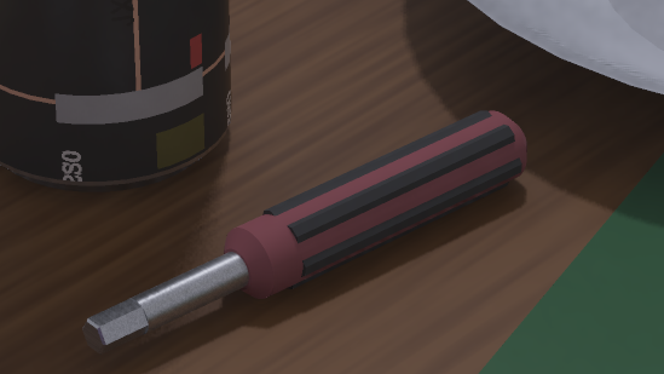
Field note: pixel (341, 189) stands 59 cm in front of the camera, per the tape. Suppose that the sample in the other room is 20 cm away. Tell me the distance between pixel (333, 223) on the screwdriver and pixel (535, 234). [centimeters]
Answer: 4
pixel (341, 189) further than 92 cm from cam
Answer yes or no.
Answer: No
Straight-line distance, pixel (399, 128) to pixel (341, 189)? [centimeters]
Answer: 5
